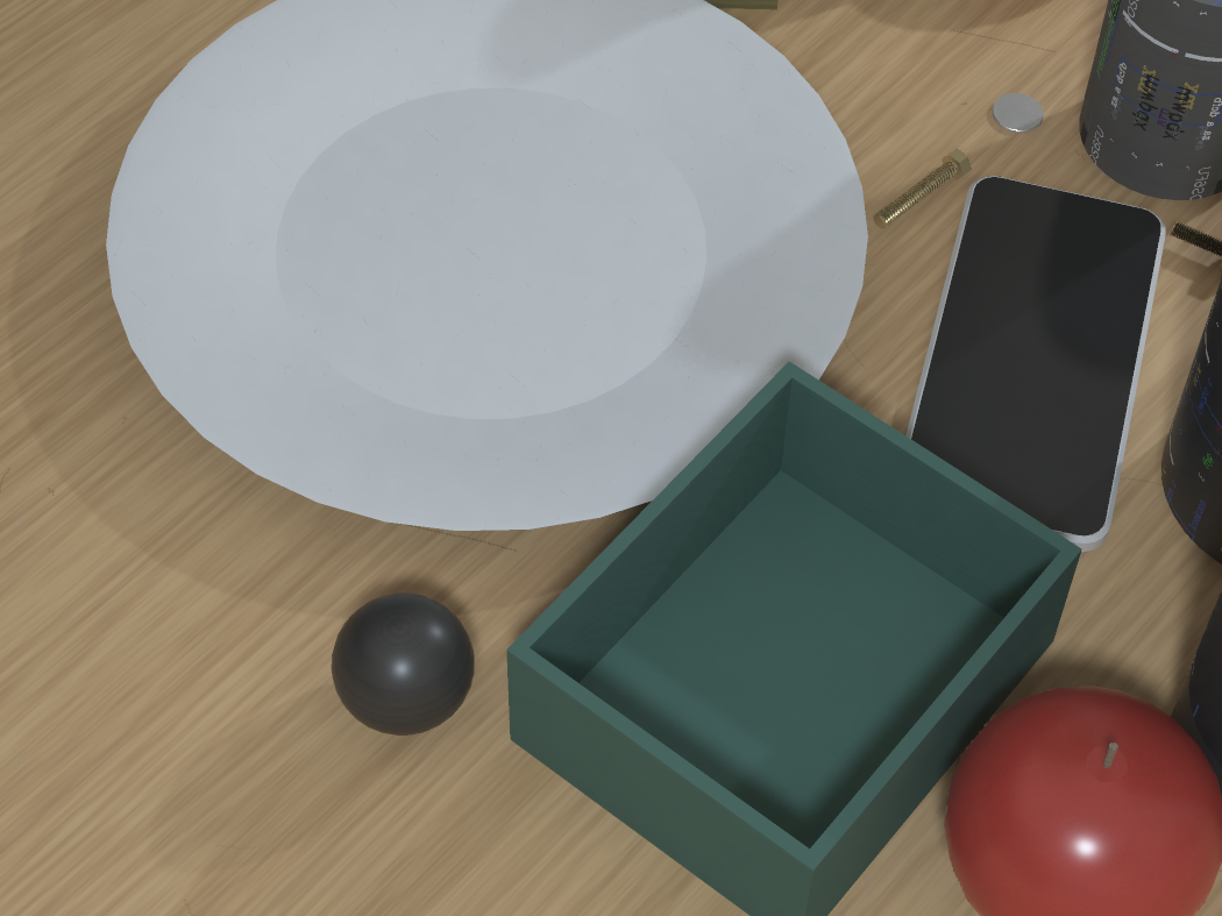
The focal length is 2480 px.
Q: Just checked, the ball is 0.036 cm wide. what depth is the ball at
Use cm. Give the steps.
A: 0.036 cm can't be right, so I'll go by the picture.
Real span ≈ 4.2 cm
Edge pixels: (352, 714), (453, 613)
Span in the image = √((453 - 352)² + (714 - 613)²) = 143 px
Depth = focal length · real span / span in the image = 2480 · 4.2 / 143 = 72.8 cm
